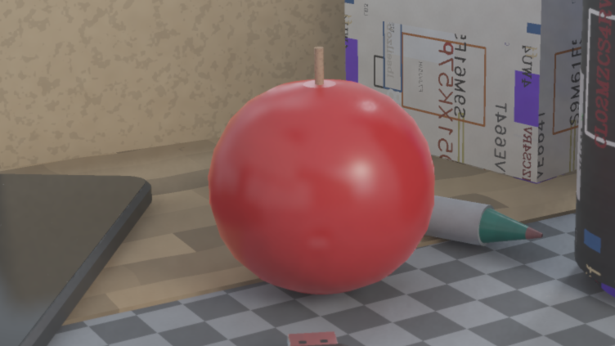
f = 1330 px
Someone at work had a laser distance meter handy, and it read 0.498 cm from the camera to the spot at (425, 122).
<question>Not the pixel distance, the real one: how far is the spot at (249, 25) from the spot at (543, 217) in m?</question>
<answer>around 0.153 m</answer>
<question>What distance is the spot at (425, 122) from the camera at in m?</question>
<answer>That 0.498 cm doesn't fit this picture. I'd estimate 0.498 m.</answer>
